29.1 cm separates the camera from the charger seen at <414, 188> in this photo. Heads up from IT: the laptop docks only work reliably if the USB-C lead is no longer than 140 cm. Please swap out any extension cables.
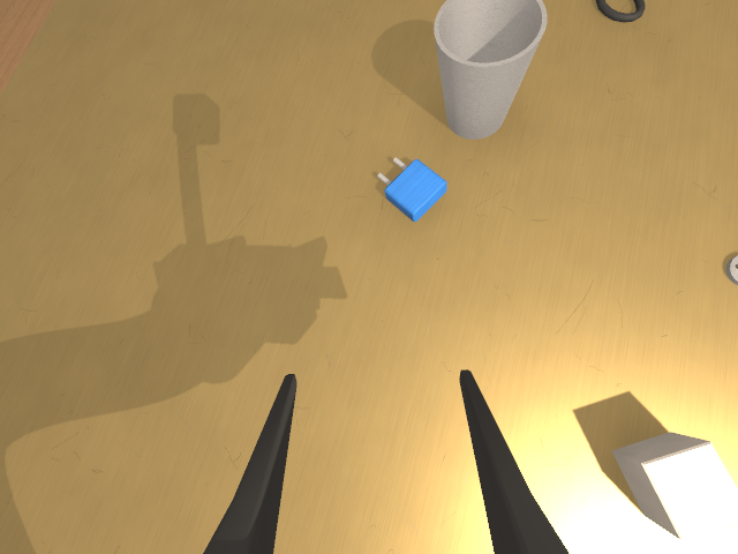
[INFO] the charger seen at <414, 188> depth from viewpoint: 29.1 cm
